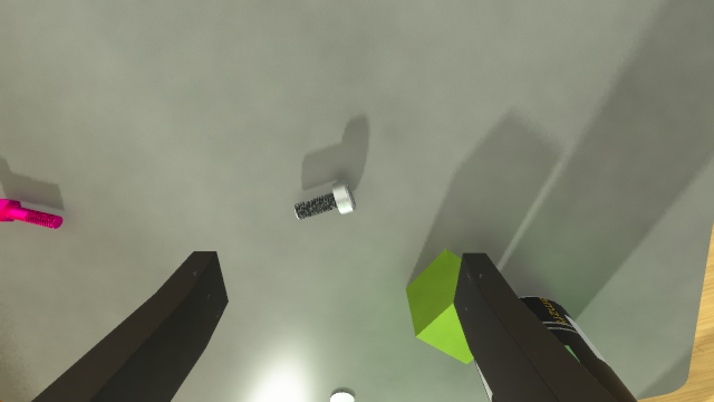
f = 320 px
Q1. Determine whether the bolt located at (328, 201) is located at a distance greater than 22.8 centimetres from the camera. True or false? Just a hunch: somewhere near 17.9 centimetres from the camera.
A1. false

